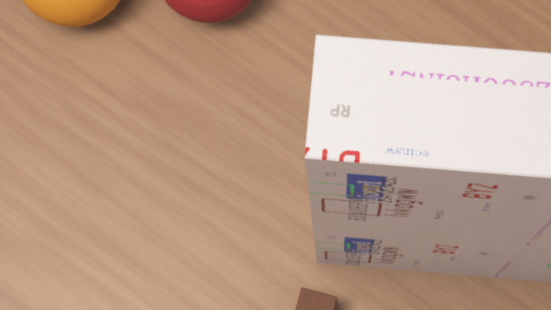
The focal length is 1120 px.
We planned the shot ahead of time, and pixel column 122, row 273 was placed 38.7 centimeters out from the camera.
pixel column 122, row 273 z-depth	38.7 centimeters.
